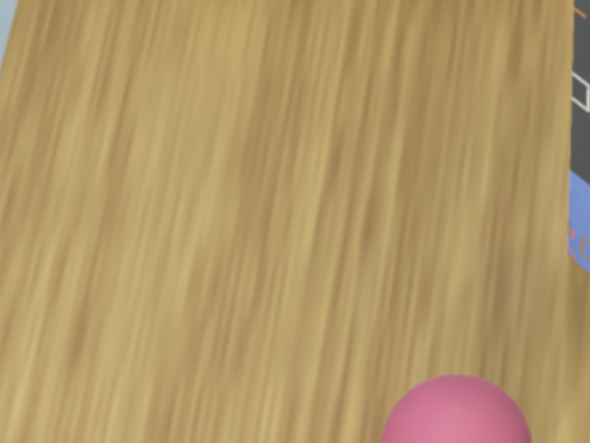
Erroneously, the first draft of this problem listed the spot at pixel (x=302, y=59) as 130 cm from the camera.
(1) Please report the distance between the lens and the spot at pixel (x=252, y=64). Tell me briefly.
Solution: I'd estimate 97 cm.
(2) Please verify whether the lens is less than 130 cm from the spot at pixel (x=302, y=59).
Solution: yes
